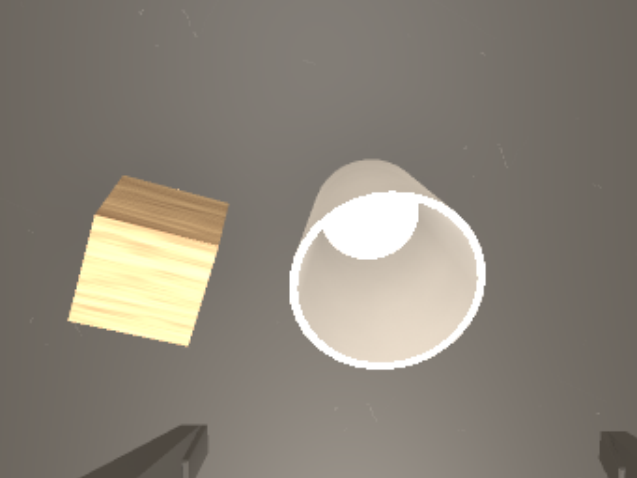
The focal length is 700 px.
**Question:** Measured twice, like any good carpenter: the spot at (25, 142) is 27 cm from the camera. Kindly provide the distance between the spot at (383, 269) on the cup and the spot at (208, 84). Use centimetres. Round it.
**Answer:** 10 cm.

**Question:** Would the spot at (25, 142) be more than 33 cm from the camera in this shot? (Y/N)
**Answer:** N.

